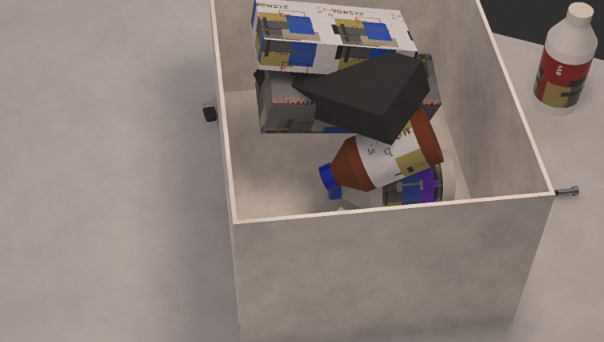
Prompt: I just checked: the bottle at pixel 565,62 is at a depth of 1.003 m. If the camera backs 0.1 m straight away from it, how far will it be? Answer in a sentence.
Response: That comes to 1.103 m.

